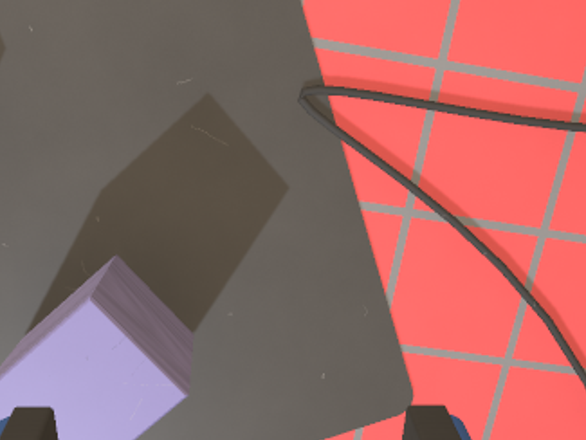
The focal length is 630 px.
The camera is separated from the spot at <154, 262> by 241 mm.
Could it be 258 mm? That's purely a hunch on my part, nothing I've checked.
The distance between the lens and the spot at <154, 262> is 241 mm.
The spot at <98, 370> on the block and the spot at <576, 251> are 191 mm apart.
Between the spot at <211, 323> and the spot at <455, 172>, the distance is 111 mm.
